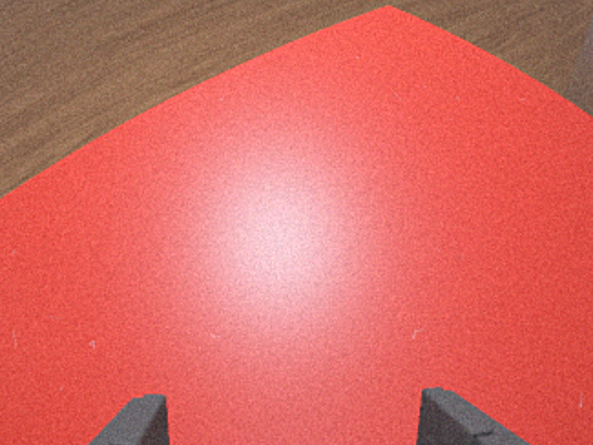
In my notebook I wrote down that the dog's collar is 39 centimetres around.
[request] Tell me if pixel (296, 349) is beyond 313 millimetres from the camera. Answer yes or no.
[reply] No.
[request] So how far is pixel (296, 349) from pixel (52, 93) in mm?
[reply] 1756 millimetres.
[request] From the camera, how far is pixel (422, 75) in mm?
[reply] 432 millimetres.
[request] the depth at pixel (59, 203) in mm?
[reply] 326 millimetres.
